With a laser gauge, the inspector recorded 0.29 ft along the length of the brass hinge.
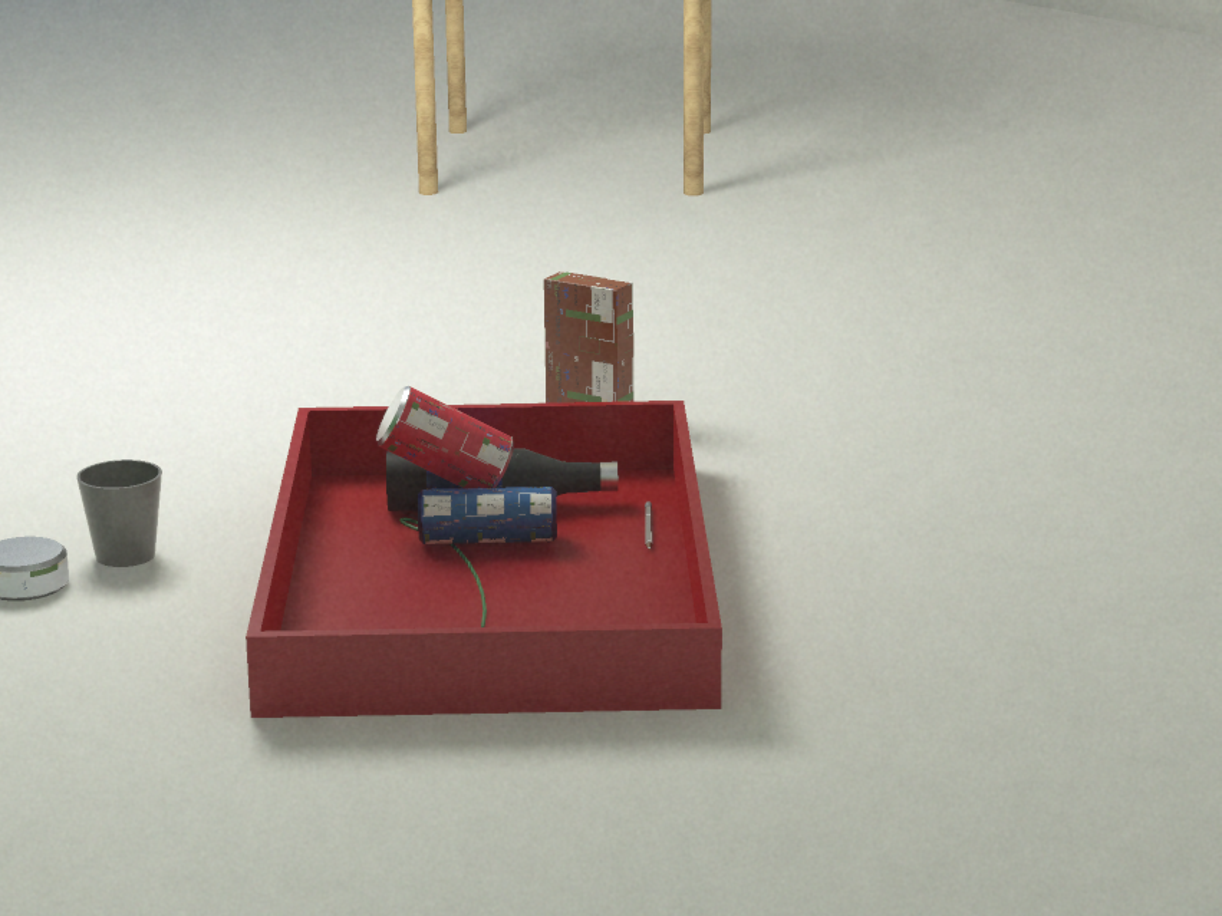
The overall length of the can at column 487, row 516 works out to 0.4 ft.
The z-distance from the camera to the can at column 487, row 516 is 8.9 ft.
